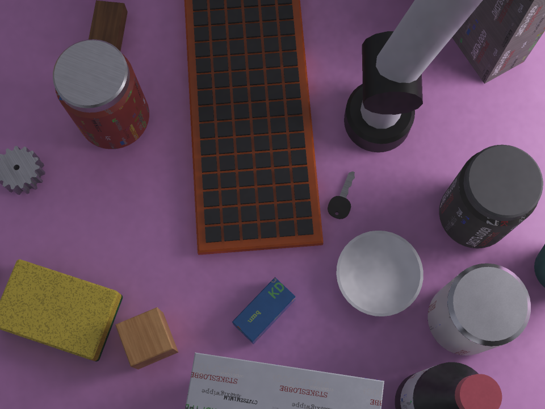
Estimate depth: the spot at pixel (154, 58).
Roughly 34.8 inches.
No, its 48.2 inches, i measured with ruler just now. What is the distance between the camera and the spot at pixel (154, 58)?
48.2 inches.
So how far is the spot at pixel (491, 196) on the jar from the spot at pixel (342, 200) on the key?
Roughly 9.6 inches.
